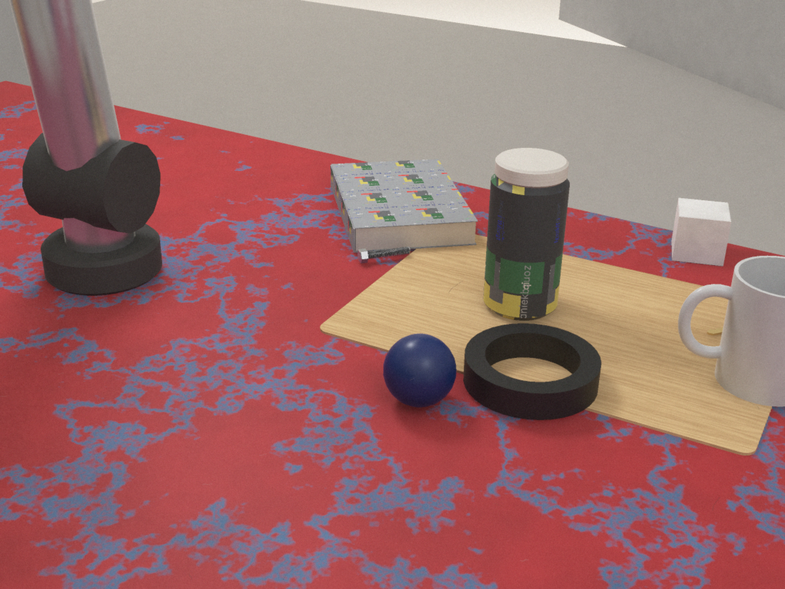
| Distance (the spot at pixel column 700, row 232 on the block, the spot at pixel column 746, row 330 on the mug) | 25 cm |
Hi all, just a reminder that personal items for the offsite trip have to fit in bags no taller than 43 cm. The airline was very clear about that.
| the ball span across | 6 cm |
